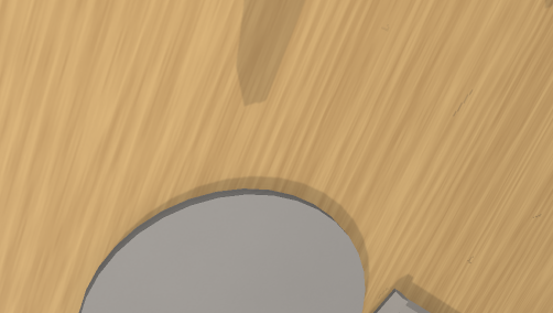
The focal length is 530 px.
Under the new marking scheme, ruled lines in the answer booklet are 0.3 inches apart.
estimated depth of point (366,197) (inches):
7
